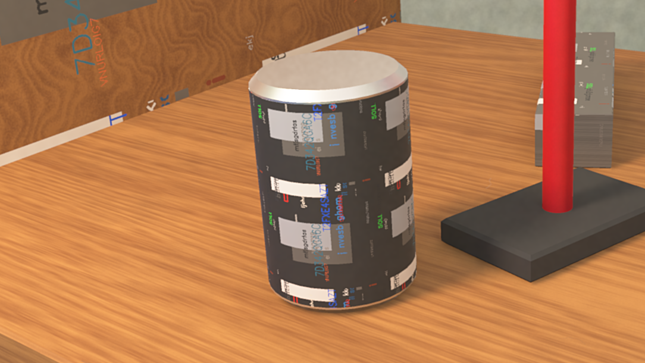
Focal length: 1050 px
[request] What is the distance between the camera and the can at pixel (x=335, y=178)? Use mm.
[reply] 466
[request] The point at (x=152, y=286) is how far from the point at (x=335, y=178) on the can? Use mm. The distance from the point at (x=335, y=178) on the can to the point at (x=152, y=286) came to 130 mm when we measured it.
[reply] 130
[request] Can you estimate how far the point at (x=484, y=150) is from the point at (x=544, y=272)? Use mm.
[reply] 185
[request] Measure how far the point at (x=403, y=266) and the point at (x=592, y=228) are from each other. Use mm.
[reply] 103
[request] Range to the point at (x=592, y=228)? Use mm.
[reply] 532
